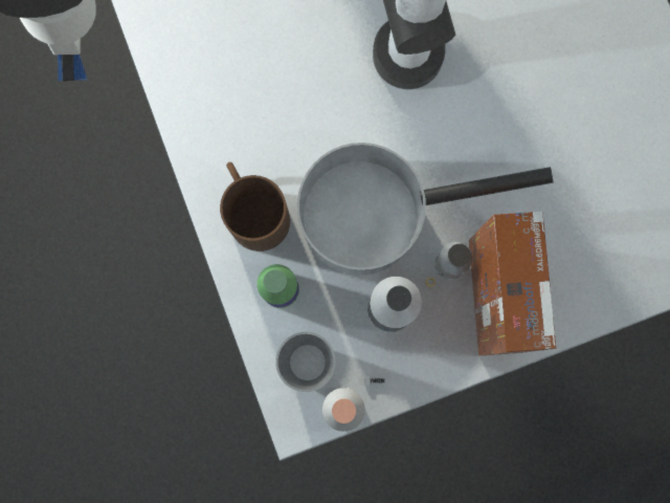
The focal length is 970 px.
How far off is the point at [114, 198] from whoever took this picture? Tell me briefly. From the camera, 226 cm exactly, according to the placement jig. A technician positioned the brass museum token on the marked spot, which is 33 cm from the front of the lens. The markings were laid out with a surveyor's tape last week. The camera is separated from the point at [114, 198] by 226 cm.
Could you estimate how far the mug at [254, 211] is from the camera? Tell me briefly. The mug at [254, 211] sits 137 cm from the camera.
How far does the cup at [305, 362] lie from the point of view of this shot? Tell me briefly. The camera sees the cup at [305, 362] at a depth of 135 cm.
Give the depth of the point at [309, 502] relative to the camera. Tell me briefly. Along the camera's viewing axis, the point at [309, 502] is 217 cm out.
